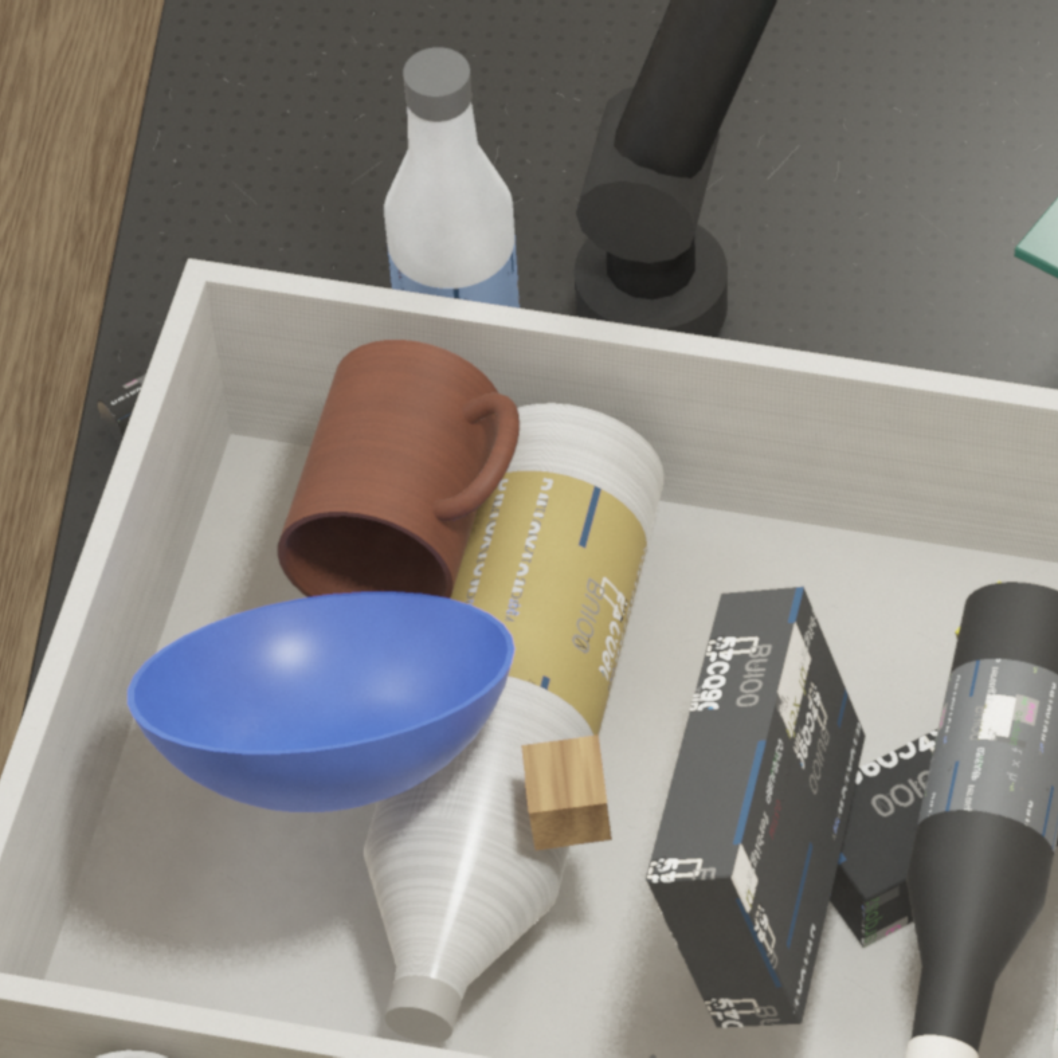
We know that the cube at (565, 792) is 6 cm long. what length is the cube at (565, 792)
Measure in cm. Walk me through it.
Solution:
Real size = 6.0 cm (your figure)
No estimate is needed, so the answer is 6.0 cm.
